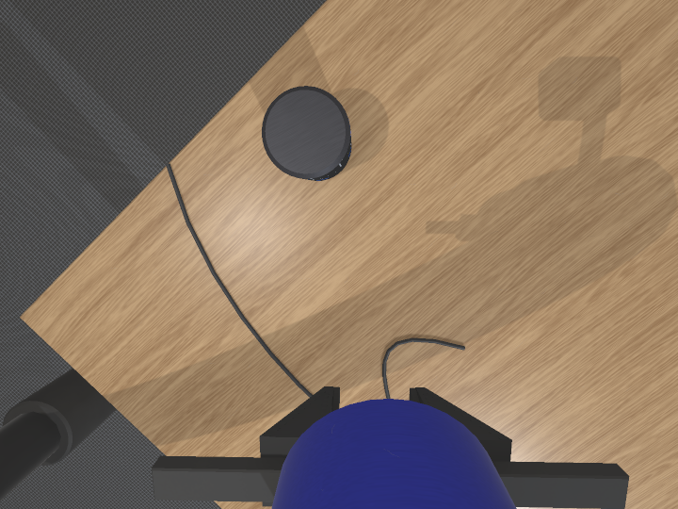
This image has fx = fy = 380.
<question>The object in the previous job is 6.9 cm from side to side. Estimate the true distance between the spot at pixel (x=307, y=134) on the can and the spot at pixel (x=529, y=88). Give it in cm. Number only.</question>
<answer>25.5</answer>
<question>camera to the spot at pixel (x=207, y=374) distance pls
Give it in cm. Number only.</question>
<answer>47.3</answer>
